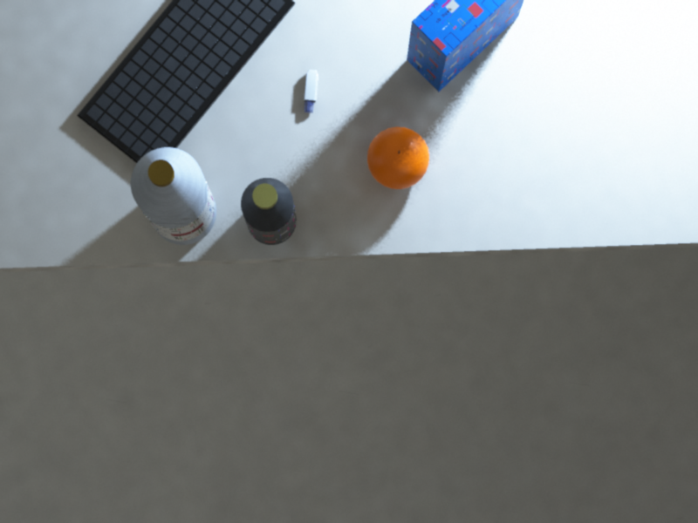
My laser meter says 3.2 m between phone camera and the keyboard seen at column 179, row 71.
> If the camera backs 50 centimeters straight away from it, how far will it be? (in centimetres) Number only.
370
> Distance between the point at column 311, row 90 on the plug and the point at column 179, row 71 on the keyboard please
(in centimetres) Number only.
22
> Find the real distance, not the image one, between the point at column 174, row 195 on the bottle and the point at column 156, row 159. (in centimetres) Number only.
6
